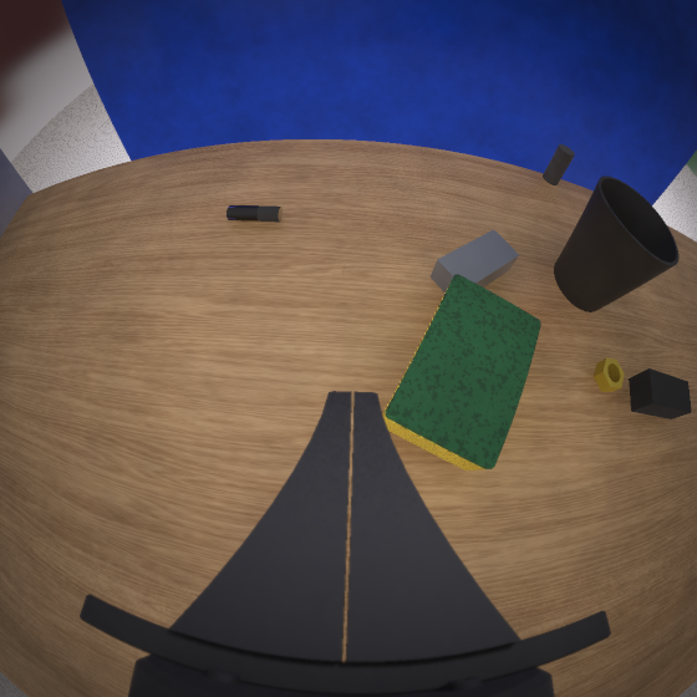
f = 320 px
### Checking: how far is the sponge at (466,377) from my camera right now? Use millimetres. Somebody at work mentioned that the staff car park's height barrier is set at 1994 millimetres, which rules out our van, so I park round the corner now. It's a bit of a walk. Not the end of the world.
174 millimetres

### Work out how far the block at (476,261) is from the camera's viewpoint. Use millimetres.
225 millimetres

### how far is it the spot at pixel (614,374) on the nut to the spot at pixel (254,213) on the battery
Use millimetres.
347 millimetres

